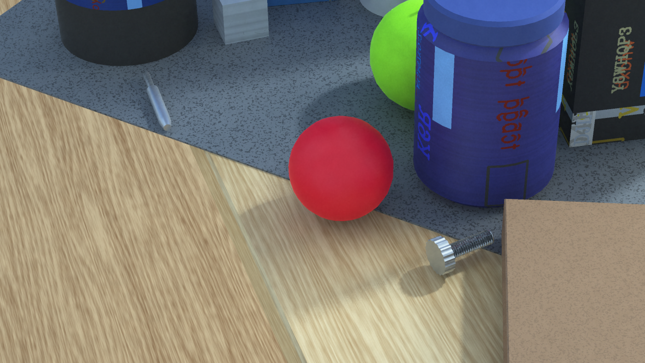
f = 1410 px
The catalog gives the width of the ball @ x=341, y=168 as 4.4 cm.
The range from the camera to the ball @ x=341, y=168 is 58.2 cm.
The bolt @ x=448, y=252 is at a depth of 57.4 cm.
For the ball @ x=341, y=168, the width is 4.4 cm.
